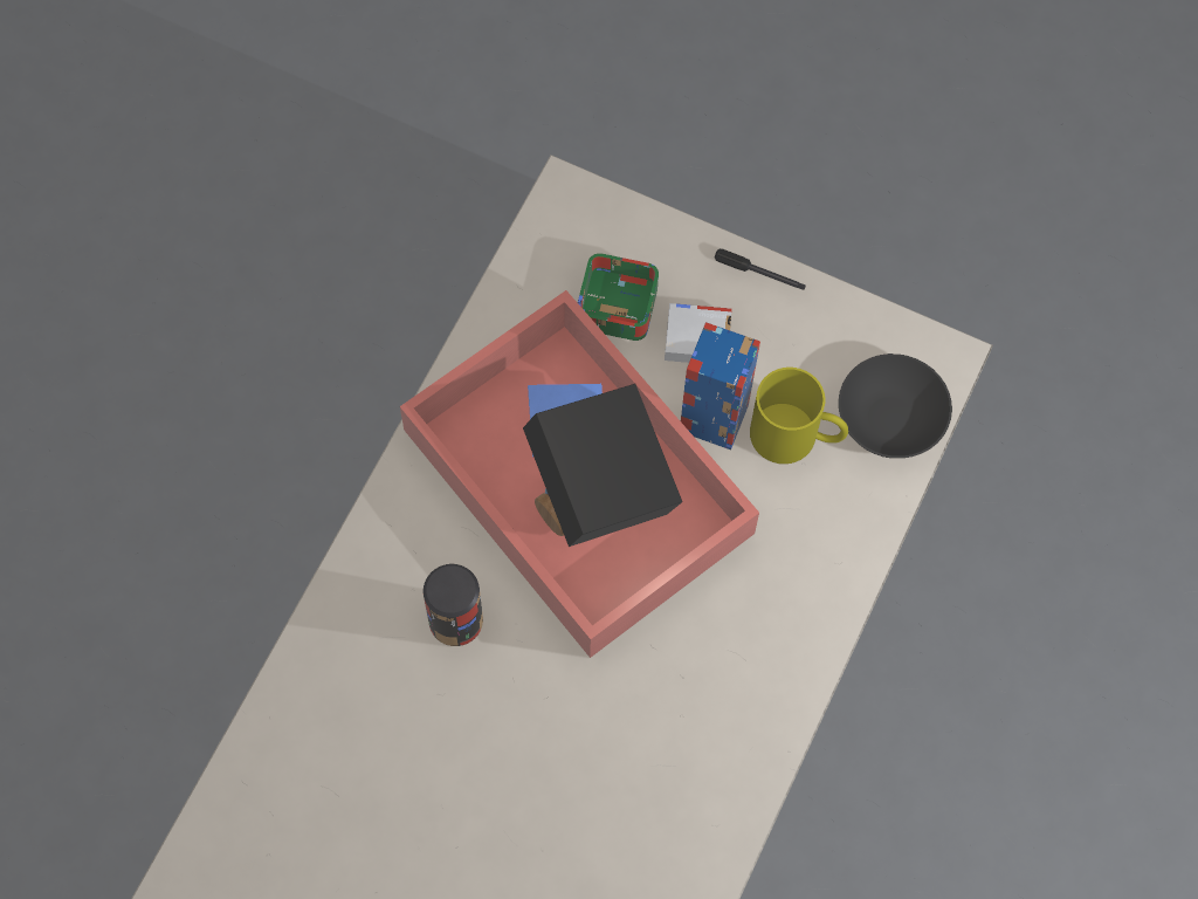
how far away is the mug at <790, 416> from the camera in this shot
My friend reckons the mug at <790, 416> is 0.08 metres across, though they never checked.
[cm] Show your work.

Physical size ≈ 10.0 cm
Endpoints: (750, 432), (823, 398)
Size in pixels = √((823 - 750)² + (432 - 398)²) = 81 px
Focal length ≈ 2210 px
Distance from the camera = focal length × physical size / size in pixels = 2210 × 10.0 / 81 = 272.8 cm
